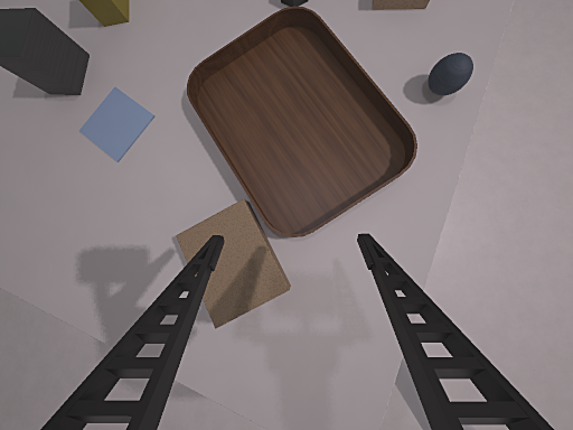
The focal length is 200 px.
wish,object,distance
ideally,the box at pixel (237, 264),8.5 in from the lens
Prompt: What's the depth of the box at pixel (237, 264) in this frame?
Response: 8.7 in

